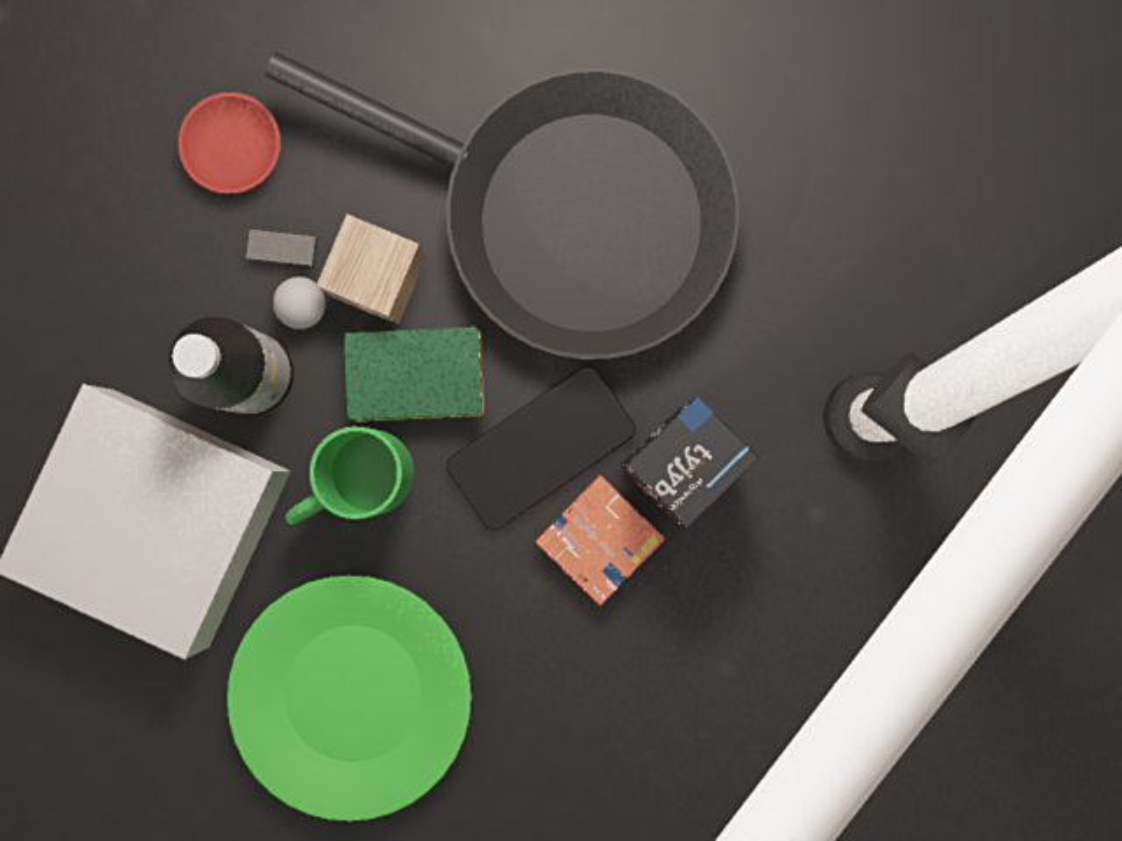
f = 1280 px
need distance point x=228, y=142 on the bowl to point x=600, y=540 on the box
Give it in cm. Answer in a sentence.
Point x=228, y=142 on the bowl and point x=600, y=540 on the box are 46.2 cm apart.
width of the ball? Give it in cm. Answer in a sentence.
The span of the ball from edge to edge is 4 cm.
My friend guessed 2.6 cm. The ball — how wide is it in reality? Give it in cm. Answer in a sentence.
The ball has a width of 4 cm.
